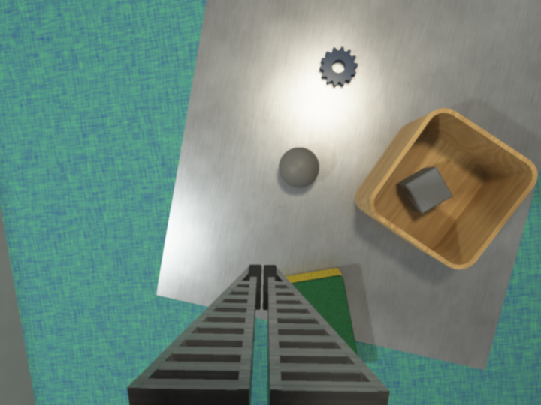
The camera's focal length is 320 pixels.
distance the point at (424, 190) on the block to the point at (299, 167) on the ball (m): 0.12
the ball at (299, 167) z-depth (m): 0.29
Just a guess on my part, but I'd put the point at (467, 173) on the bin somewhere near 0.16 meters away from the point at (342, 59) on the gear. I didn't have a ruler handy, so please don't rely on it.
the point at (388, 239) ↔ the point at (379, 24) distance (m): 0.22
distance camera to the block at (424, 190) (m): 0.29
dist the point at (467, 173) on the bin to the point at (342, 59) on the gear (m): 0.17
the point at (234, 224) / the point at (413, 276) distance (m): 0.2
